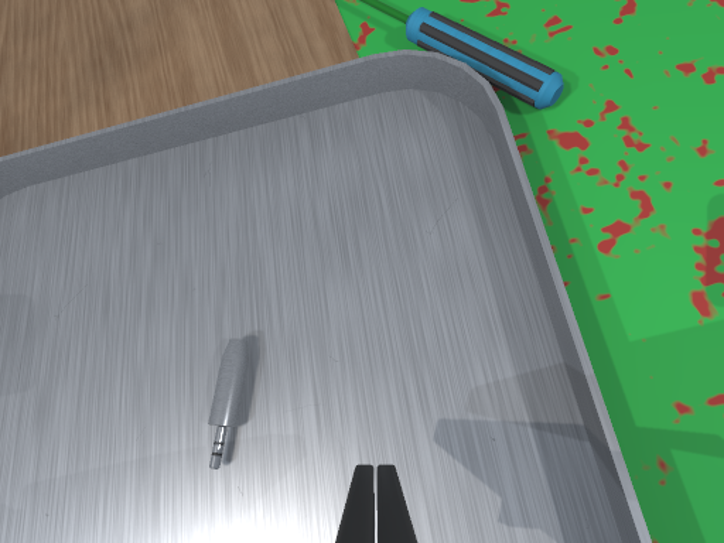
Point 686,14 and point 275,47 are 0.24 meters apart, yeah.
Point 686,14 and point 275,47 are 0.24 meters apart.
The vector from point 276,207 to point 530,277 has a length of 0.137 meters.
